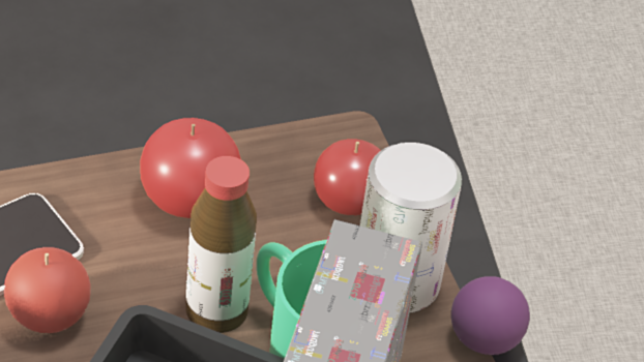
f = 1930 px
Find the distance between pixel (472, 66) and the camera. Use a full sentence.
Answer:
In camera coordinates, pixel (472, 66) has a depth of 2.69 m.
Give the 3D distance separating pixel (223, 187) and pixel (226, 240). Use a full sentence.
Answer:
The vector from pixel (223, 187) to pixel (226, 240) has a length of 0.05 m.
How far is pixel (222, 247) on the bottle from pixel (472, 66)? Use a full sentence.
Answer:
Taking depth into account, pixel (222, 247) on the bottle and pixel (472, 66) are 1.38 m apart.
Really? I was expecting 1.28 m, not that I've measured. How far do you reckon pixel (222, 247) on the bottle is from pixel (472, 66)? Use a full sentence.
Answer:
A straight line from pixel (222, 247) on the bottle to pixel (472, 66) would be 1.38 m long.
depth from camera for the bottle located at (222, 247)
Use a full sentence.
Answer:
The bottle located at (222, 247) sits 1.35 m from the camera.
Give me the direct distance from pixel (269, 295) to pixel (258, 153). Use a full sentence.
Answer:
A string stretched from pixel (269, 295) to pixel (258, 153) would measure 0.18 m.
